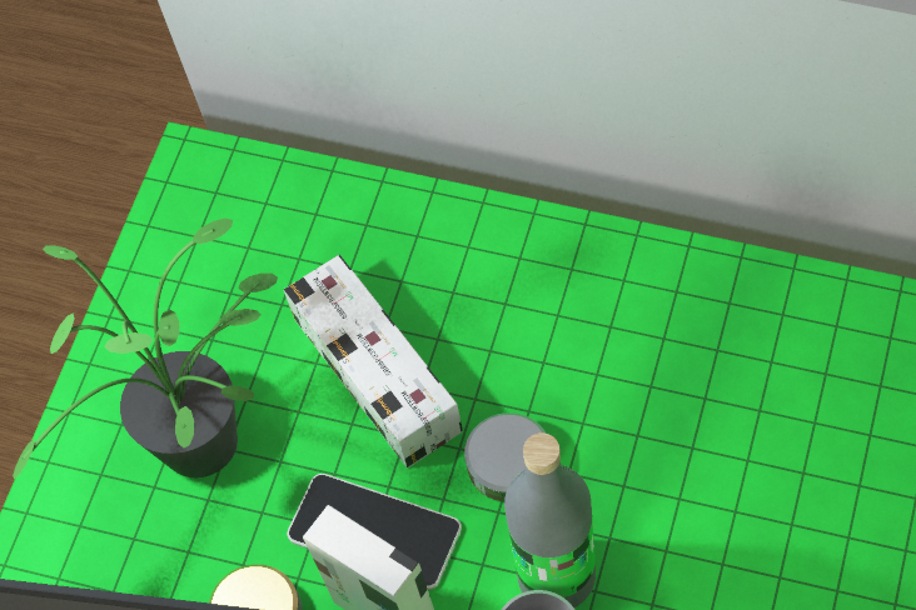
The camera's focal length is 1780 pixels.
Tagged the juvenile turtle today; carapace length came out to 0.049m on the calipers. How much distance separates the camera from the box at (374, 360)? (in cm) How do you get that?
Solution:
True size: about 7.4 cm
Edge pixels: (343, 382), (403, 337)
Size in pixels = sqrt((403 - 343)^2 + (382 - 337)^2) = 75 px
Depth = focal length * true size / size in pixels = 1780 * 7.4 / 75 = 175.6 cm
